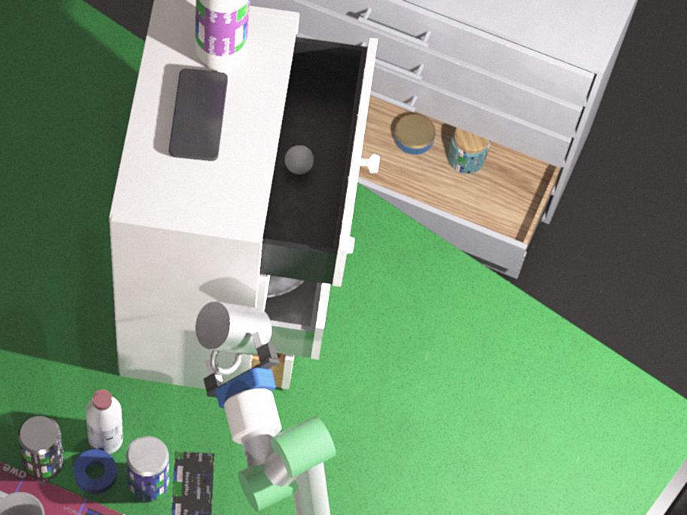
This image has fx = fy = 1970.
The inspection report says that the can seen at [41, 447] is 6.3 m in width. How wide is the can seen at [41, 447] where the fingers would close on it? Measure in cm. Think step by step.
6.3 m can't be right, so I'll go by the picture.
Distance ≈ 303.7 cm
Endpoints: (21, 451), (61, 444)
Size in pixels = √((61 - 21)² + (451 - 444)²) = 41 px
Physical size = distance · size in pixels / focal length = 303.7 · 41 / 1970 = 6.3 cm
